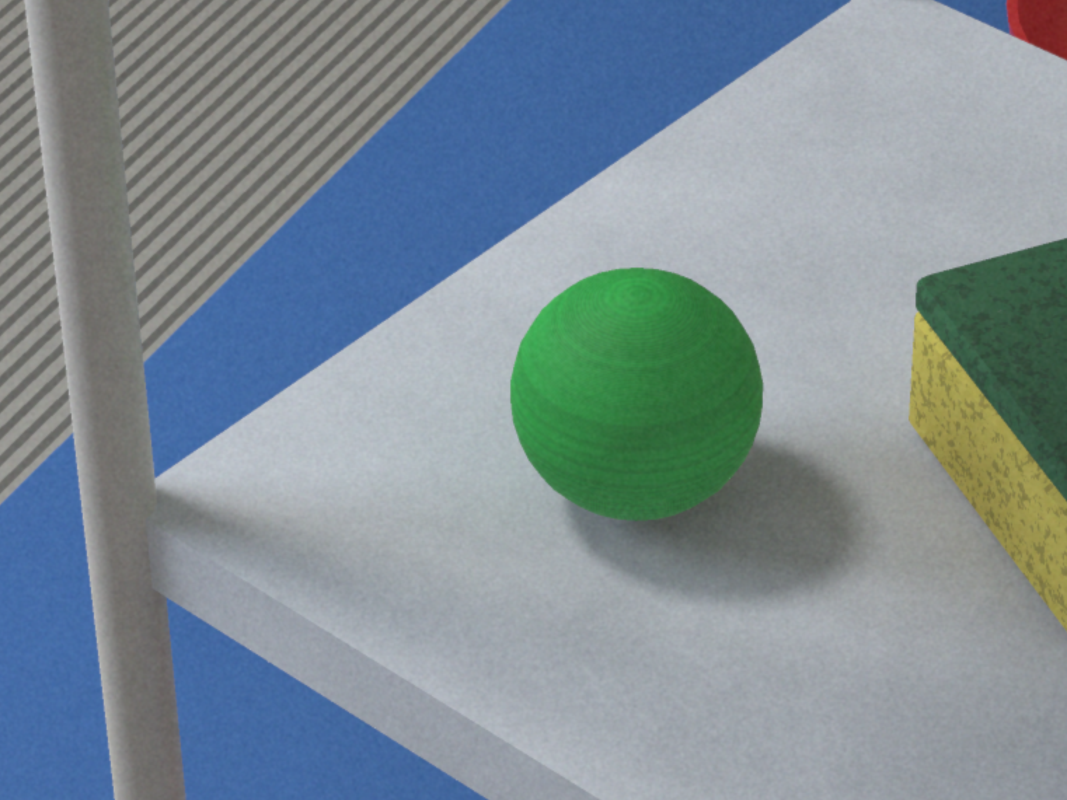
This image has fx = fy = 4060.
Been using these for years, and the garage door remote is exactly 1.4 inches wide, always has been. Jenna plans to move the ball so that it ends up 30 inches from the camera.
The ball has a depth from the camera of 26 inches.
